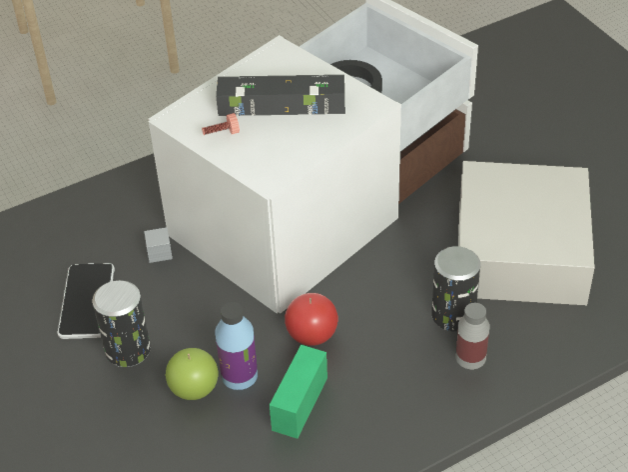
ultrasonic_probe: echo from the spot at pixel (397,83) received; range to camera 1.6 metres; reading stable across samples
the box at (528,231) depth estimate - 1.4 metres
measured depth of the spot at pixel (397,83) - 1.6 metres
